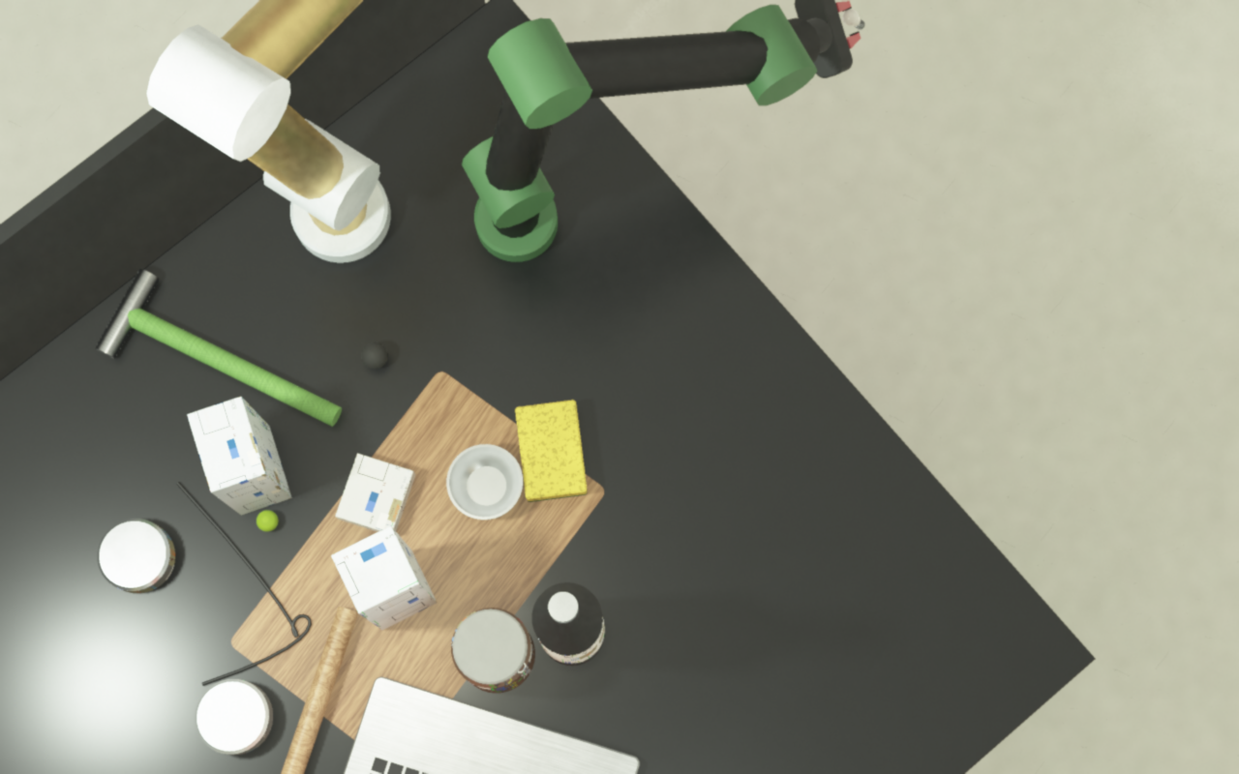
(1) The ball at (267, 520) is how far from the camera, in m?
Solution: approx. 2.28 m
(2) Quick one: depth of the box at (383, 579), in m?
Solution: approx. 2.09 m
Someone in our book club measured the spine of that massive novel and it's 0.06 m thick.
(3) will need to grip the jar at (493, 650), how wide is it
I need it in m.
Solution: approx. 0.1 m
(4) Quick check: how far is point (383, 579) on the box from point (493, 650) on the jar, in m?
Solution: approx. 0.15 m
